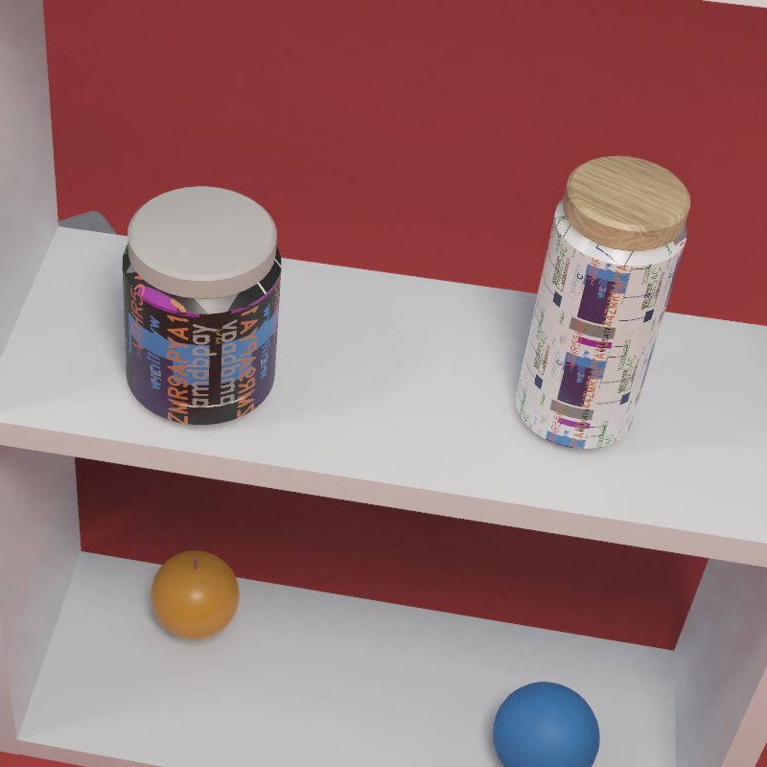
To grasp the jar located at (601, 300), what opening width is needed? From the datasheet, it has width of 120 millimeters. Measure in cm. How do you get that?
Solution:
Actual span ≈ 12.0 cm (your figure)
No estimate is needed, so the answer is 12.0 cm.
